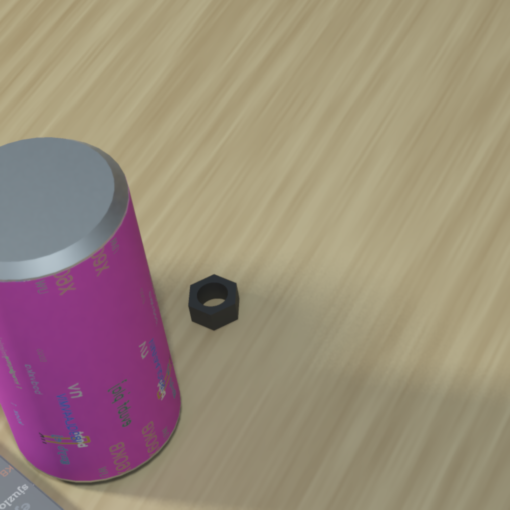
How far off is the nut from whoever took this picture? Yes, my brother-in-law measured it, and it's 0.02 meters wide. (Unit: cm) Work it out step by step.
True size: about 2.0 cm (as stated)
Opposite edges: (189, 300), (238, 304)
Size in the image = sqrt((238 - 189)^2 + (304 - 300)^2) = 49 px
Focal length: about 1480 px
Depth = focal length * true size / size in the image = 1480 * 2.0 / 49 = 60.4 cm
